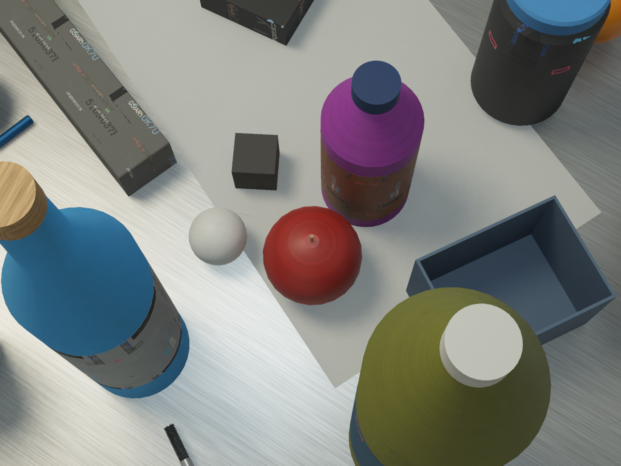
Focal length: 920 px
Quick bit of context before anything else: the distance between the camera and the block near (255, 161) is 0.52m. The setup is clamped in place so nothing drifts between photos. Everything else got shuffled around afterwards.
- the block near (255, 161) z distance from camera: 0.52m
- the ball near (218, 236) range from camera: 0.5m
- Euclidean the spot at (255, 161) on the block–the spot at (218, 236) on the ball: 0.05m
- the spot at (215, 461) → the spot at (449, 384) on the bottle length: 0.24m
